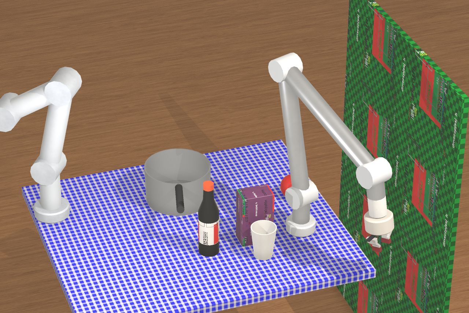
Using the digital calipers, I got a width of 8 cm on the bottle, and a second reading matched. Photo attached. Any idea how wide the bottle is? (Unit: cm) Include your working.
True span ≈ 8.0 cm (given)
There's nothing to calculate: the width is 8.0 cm.
